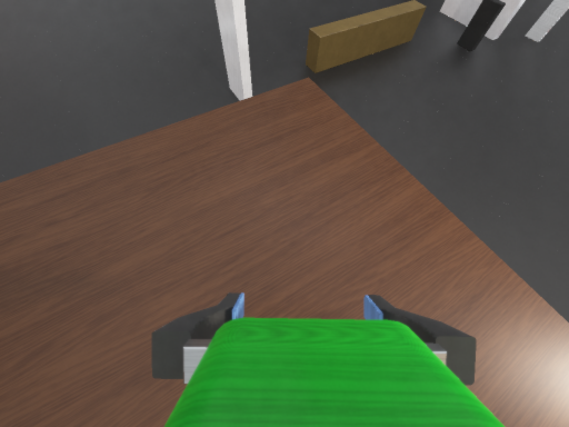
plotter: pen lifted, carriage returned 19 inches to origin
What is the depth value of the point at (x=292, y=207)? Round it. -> Roughly 11 inches.
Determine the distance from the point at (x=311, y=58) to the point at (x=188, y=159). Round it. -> Roughly 62 inches.
